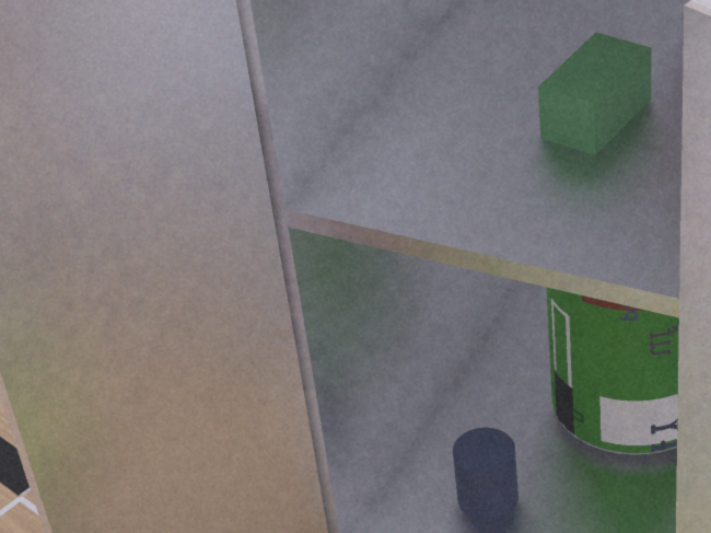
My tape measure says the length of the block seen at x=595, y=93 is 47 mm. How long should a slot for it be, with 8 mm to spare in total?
55 mm
